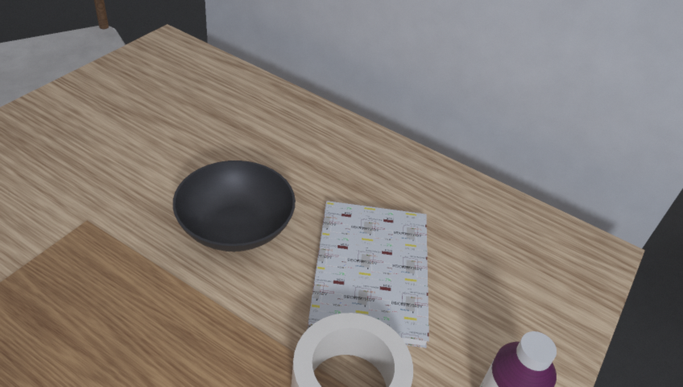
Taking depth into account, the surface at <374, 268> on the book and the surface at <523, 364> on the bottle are 8.5 in apart.
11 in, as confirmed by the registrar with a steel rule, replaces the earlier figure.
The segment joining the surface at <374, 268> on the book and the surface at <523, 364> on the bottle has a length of 11 in.
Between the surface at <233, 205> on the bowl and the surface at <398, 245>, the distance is 10.5 in.
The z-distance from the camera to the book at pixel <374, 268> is 34.7 in.
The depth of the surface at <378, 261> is 35.1 in.
